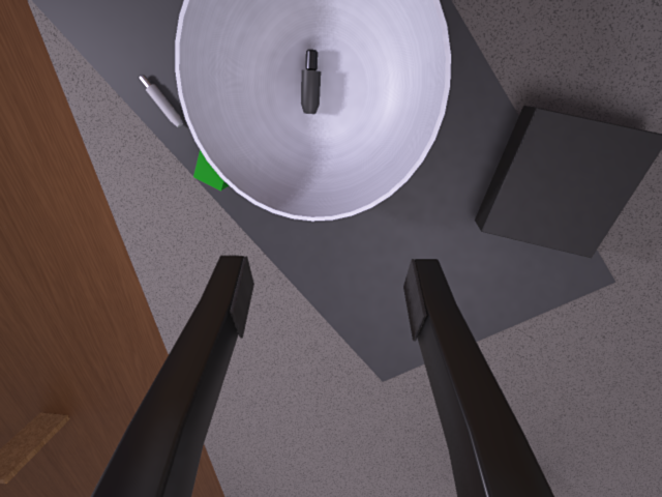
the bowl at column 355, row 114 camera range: 11 inches
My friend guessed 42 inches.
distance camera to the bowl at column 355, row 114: 11 inches
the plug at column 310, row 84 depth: 10 inches
